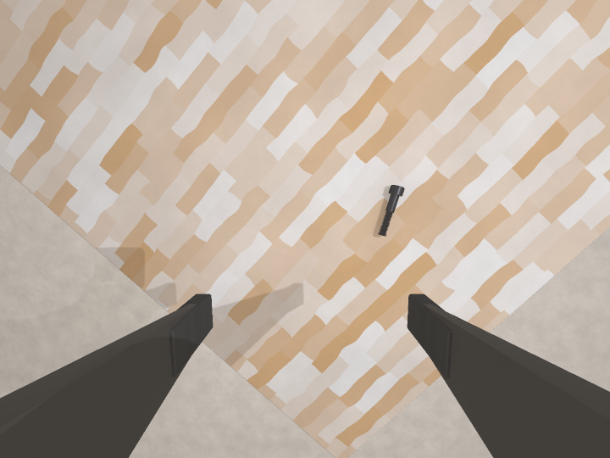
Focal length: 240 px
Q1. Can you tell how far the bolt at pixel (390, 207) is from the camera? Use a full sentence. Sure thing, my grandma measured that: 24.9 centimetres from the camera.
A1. Measured from the camera, the bolt at pixel (390, 207) is 24.9 centimetres away.

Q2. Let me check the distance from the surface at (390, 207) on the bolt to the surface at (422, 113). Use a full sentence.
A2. Measured point to point, the surface at (390, 207) on the bolt and the surface at (422, 113) are 10.1 centimetres apart.

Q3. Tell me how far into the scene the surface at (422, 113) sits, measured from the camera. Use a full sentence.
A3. Measured from the camera, the surface at (422, 113) is 24.8 centimetres away.

